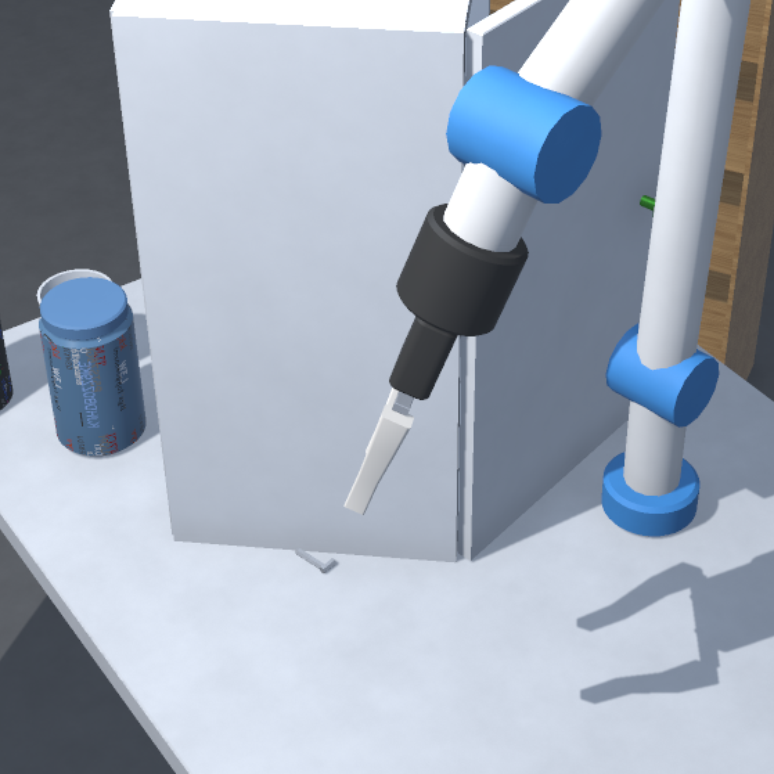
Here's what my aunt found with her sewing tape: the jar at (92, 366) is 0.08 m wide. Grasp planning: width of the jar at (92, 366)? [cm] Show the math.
Real span = 8.0 cm (your figure)
There's nothing to calculate: the width is 8.0 cm.
